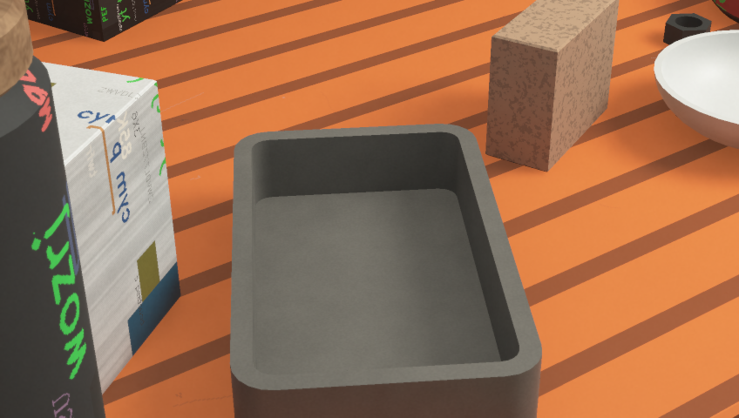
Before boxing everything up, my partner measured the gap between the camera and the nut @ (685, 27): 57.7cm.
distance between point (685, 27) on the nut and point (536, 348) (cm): 27.7
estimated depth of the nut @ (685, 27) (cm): 57.7
